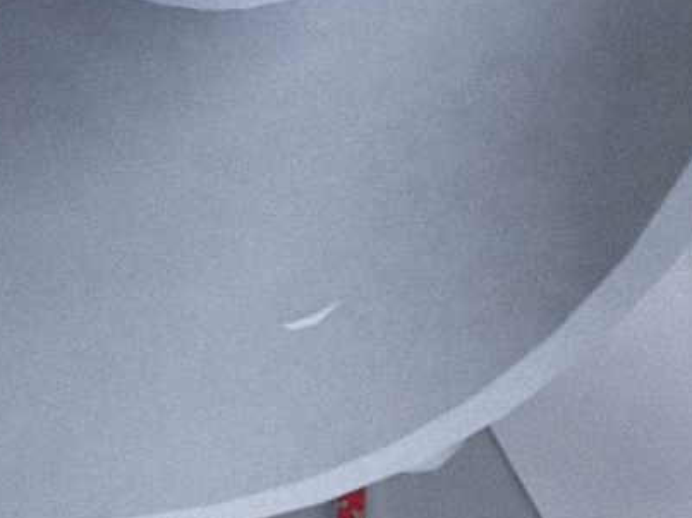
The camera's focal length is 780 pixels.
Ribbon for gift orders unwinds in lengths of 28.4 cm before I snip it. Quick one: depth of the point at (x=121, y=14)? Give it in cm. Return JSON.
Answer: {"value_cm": 13.1}
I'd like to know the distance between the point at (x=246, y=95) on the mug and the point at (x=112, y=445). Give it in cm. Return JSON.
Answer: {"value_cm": 6}
